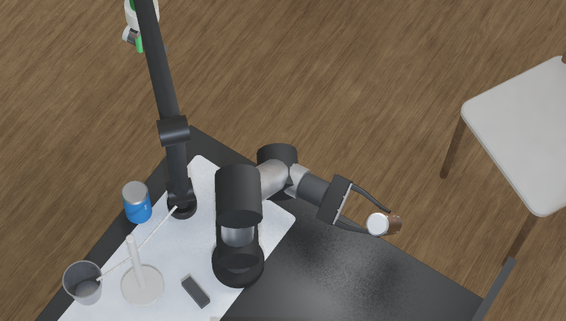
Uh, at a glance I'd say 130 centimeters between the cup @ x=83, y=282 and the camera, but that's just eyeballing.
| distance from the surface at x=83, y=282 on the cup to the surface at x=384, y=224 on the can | 70 centimeters |
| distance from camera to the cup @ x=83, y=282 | 242 centimeters |
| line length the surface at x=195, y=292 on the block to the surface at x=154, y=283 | 10 centimeters |
